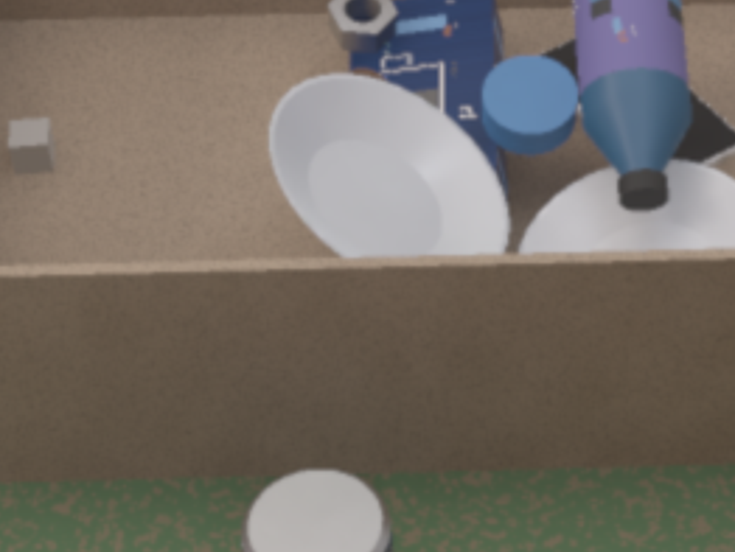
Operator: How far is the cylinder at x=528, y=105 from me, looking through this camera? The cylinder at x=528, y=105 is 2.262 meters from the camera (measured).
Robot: 2.262 meters from the camera.
